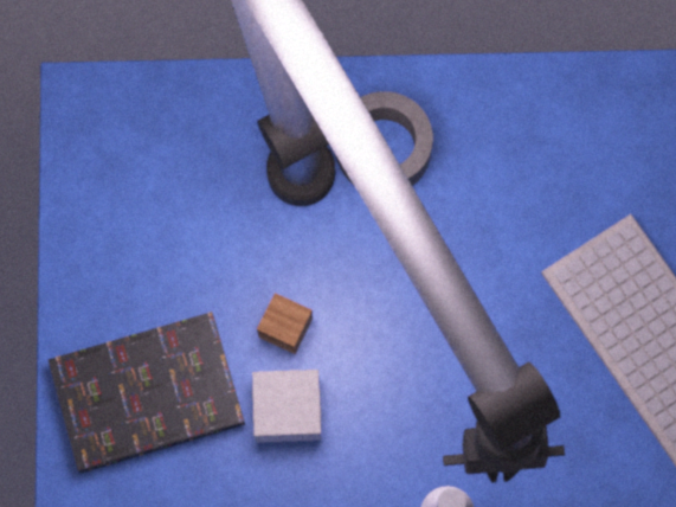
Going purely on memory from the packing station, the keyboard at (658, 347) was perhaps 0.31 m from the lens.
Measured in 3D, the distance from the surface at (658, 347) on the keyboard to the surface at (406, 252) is 0.54 m.
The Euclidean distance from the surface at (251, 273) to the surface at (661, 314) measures 0.49 m.
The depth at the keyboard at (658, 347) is 2.28 m.
